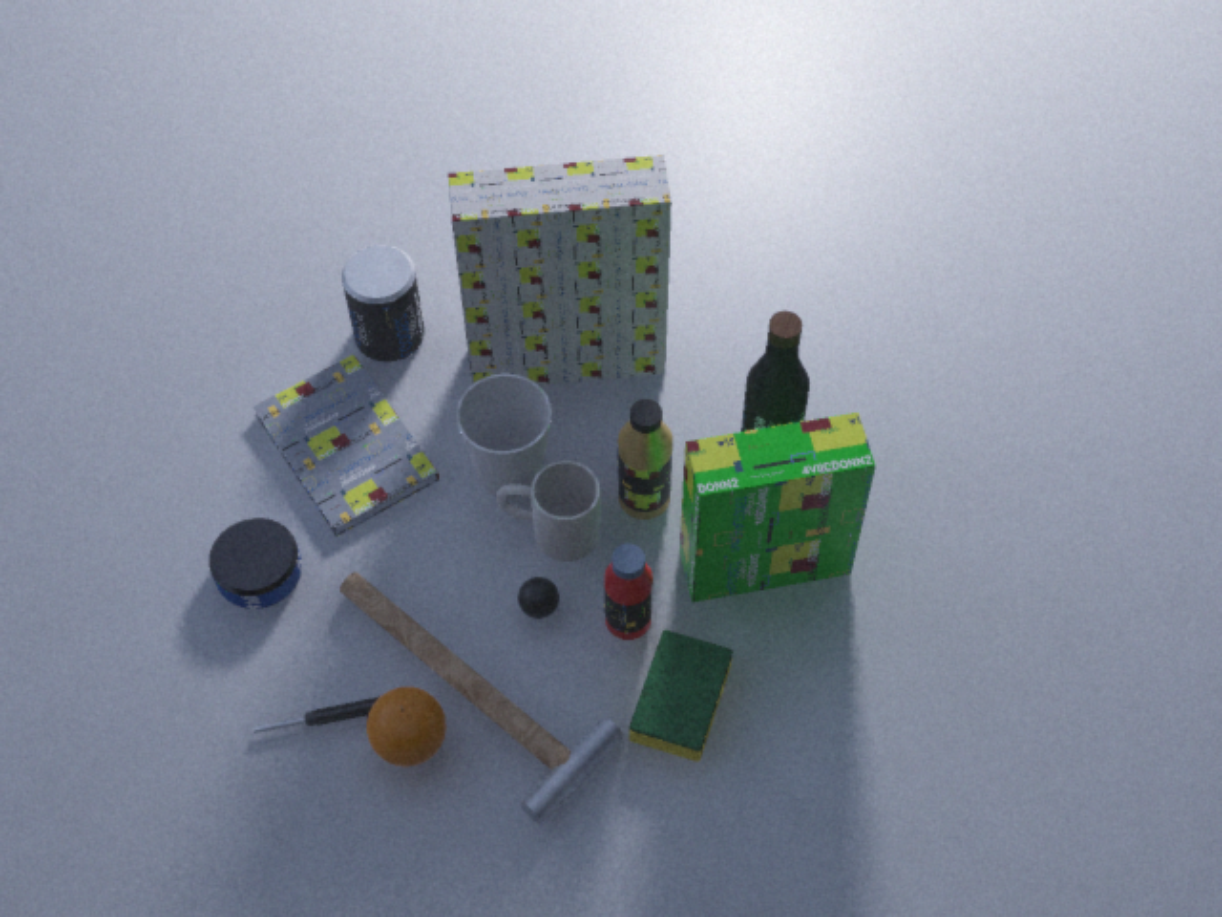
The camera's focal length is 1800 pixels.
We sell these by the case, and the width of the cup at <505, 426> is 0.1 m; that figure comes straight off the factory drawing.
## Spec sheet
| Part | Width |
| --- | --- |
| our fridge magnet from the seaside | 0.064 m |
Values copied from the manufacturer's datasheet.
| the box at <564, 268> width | 0.2 m |
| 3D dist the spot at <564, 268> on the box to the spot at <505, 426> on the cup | 0.2 m |
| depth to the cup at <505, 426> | 2 m |
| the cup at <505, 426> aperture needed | 0.1 m |
